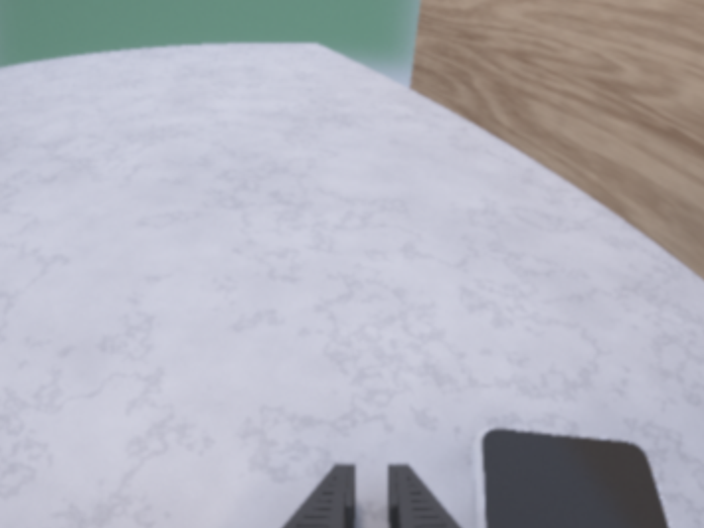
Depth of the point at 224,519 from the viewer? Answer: 13.9 cm
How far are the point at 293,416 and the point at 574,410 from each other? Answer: 11.3 cm
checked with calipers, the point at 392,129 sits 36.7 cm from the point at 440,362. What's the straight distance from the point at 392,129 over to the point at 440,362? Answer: 36.7 cm
